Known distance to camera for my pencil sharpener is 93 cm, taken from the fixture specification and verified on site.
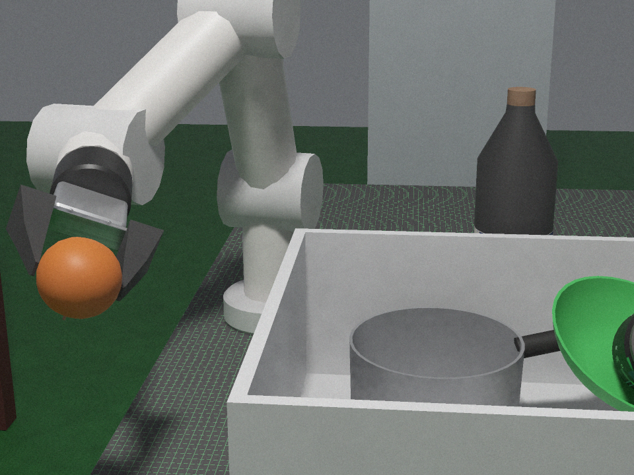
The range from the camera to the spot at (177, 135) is 526.7 cm.
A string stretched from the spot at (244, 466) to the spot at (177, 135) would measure 467 cm.
